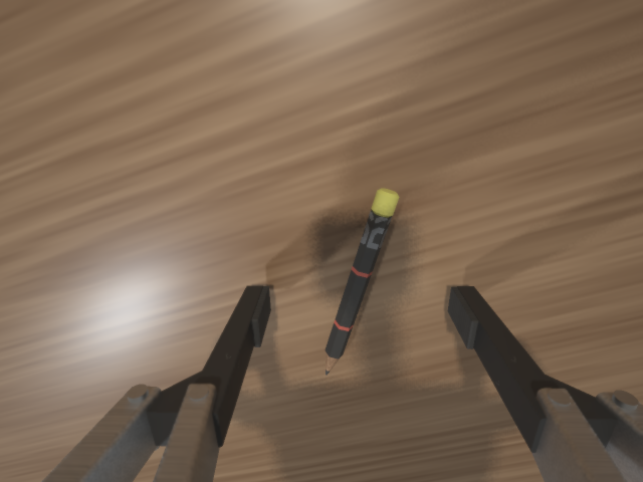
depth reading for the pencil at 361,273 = 0.134 m.
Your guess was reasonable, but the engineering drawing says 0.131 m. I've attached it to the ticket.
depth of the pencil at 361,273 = 0.131 m.
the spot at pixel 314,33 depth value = 0.108 m.
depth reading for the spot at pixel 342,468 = 0.183 m.
